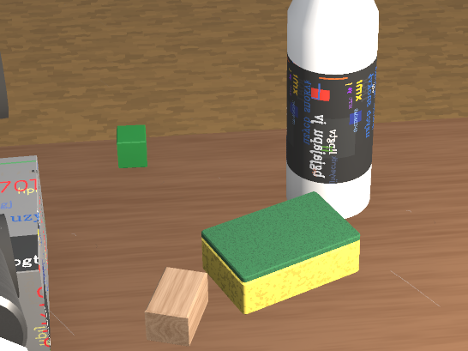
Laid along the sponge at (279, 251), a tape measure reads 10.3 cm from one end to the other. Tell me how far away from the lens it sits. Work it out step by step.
Real size = 10.3 cm (as stated)
Endpoints: (210, 277), (352, 227)
Size in the image = sqrt((352 - 210)**2 + (277 - 227)**2) = 151 px
Focal length ~ 1400 px
Distance from the camera = focal length * real size / size in the image = 1400 * 10.3 / 151 = 95.5 cm
